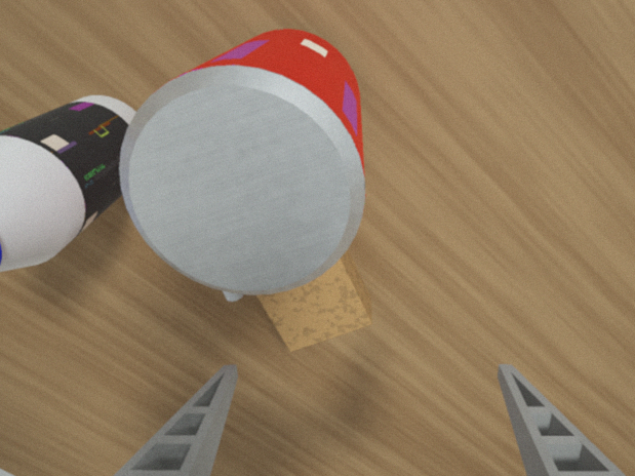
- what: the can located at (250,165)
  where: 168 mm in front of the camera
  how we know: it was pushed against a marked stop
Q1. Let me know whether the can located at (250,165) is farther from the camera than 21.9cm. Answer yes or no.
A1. no

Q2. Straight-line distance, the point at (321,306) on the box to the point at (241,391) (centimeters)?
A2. 14cm

